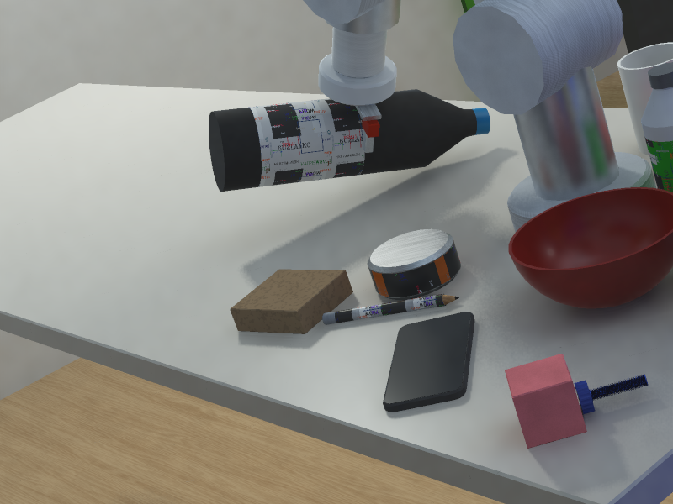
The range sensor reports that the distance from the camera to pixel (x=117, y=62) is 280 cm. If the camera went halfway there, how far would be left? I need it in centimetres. That would be 140 cm.
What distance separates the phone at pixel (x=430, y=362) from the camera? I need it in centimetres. 93.3 cm.
